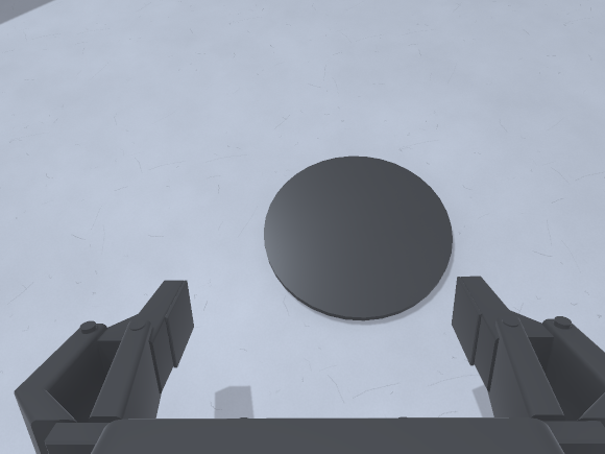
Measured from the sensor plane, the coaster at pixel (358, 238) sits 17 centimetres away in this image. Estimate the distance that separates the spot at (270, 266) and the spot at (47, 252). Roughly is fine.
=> 9 centimetres
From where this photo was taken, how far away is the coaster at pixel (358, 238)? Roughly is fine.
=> 17 centimetres
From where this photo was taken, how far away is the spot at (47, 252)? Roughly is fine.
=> 18 centimetres
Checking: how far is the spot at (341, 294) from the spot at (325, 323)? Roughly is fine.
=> 1 centimetre
